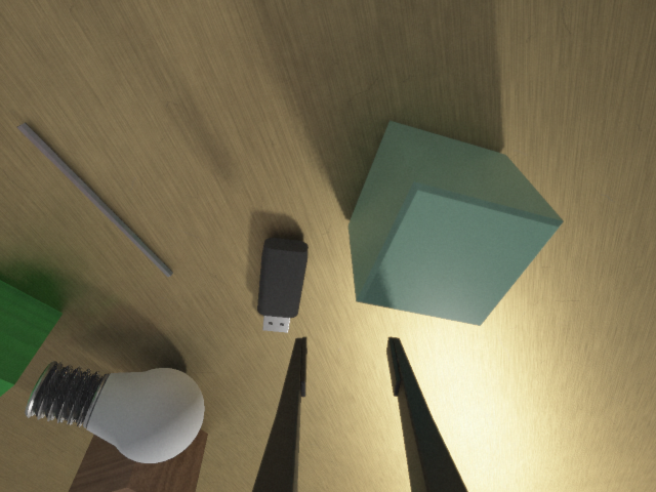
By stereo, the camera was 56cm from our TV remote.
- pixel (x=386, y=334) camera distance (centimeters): 19.9
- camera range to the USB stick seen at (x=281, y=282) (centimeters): 16.4
